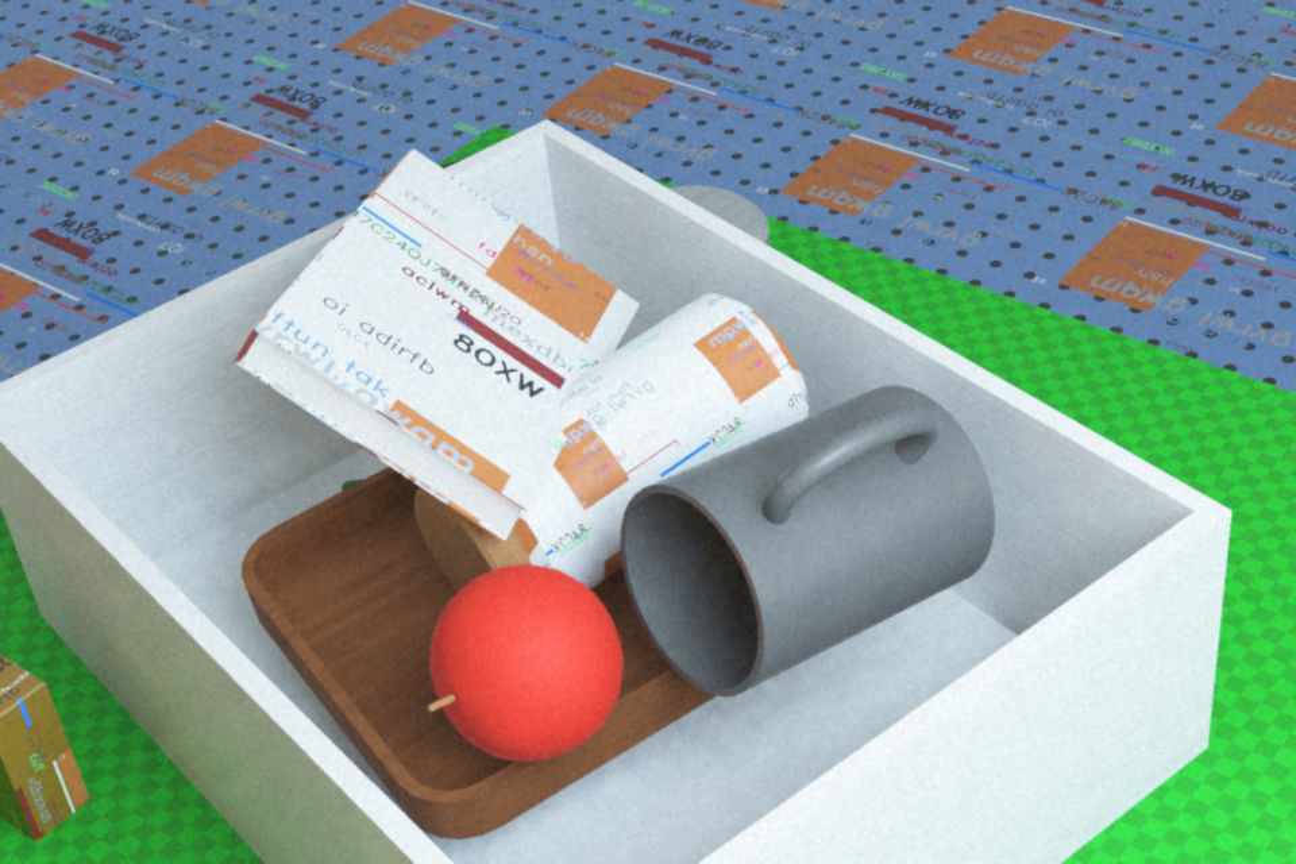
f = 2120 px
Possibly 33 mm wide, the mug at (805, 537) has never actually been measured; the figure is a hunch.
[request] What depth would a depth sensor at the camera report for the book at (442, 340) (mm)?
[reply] Around 816 mm.
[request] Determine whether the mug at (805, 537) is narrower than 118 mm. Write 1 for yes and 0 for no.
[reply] 1
